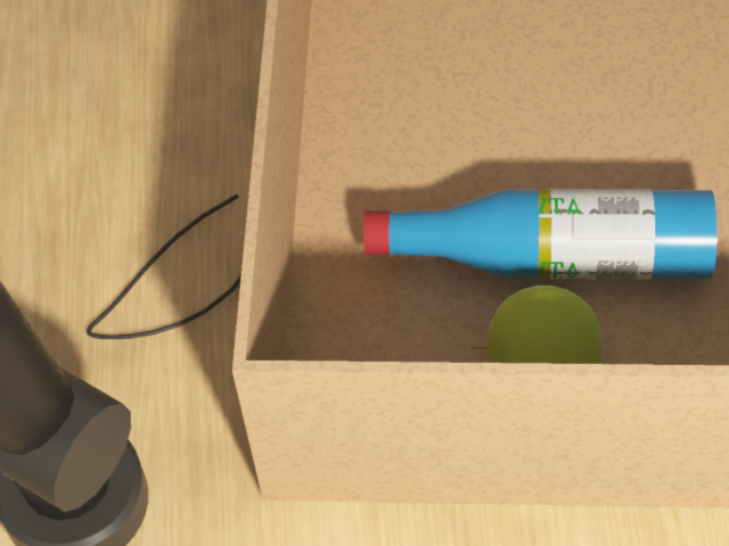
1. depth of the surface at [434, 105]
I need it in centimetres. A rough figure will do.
126 cm
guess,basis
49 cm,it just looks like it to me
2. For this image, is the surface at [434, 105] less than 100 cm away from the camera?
No
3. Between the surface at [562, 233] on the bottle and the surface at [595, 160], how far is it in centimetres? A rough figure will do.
12 cm
